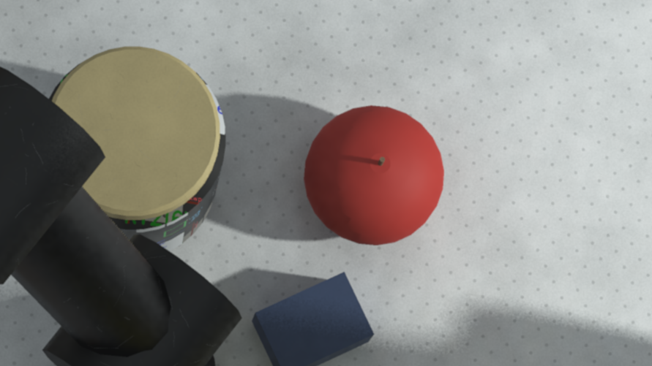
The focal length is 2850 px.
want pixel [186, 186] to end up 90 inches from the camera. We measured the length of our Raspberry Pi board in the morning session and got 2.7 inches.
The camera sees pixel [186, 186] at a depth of 52 inches.
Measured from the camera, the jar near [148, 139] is 52 inches away.
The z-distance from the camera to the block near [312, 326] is 55 inches.
